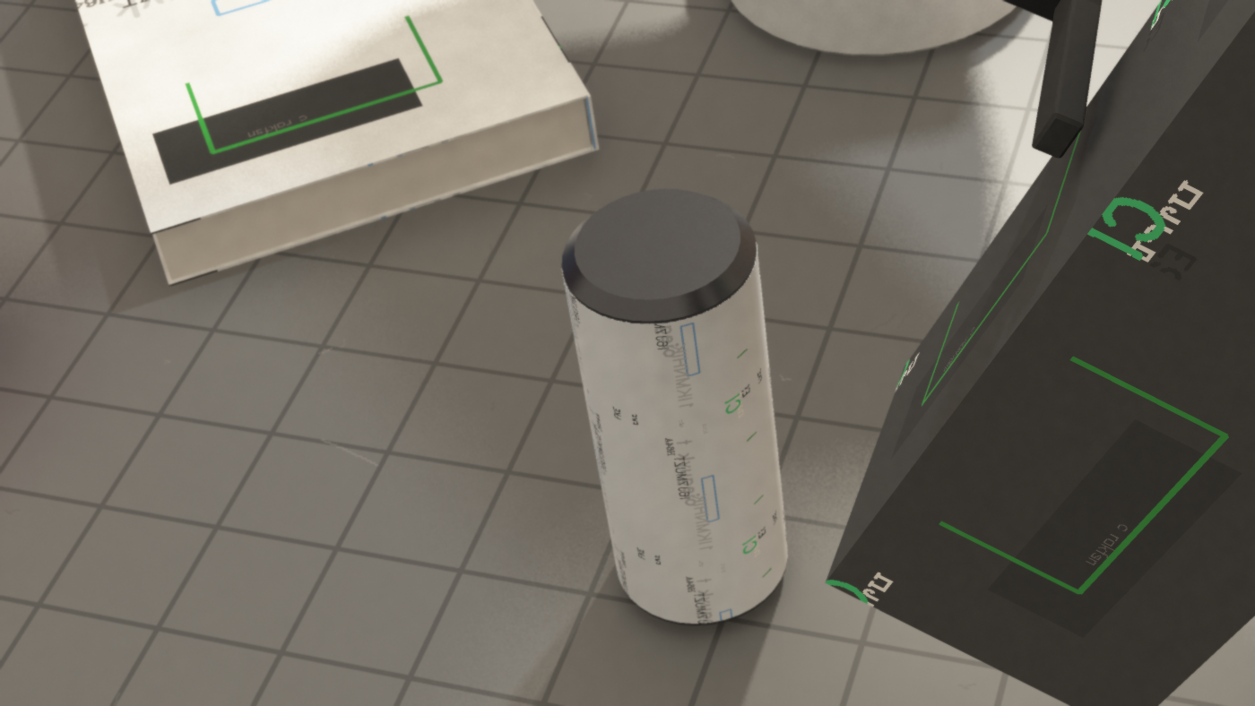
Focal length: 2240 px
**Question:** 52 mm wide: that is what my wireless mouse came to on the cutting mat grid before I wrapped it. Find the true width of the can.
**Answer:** 52 mm

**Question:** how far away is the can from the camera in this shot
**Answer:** 607 mm

